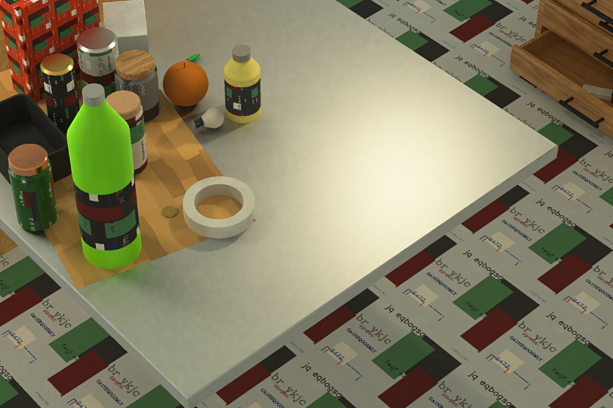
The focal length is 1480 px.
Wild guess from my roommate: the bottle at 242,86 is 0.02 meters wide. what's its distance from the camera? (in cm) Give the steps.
Actual span ≈ 5.6 cm
Opposite edges: (224, 84), (260, 83)
Span in pixels = √((260 − 224)² + (84 − 83)²) = 36 px
Distance = focal length × actual span / span in pixels = 1480 × 5.6 / 36 = 230.2 cm
